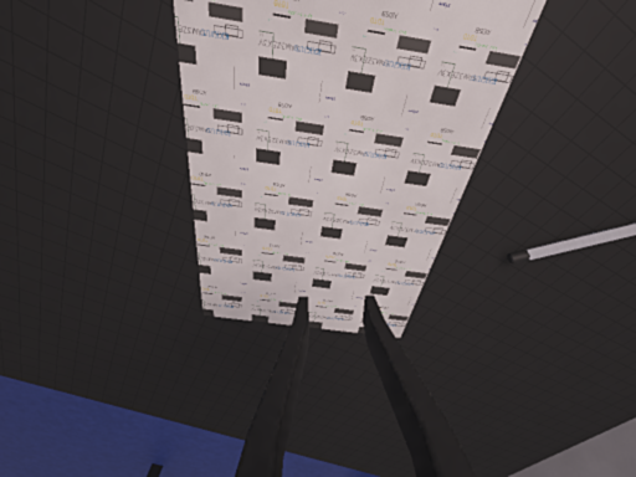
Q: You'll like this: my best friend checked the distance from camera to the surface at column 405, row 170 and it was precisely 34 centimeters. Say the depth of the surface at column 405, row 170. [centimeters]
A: 34
